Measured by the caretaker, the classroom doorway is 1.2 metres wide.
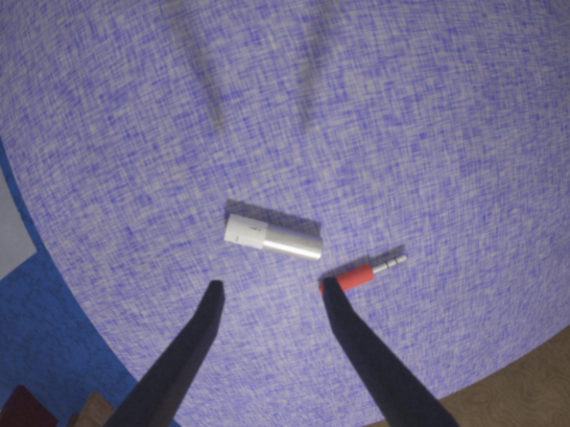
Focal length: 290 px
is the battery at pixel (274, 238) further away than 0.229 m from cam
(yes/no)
no
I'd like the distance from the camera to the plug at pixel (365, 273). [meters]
0.207 m
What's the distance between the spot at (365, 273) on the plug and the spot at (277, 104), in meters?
0.133 m
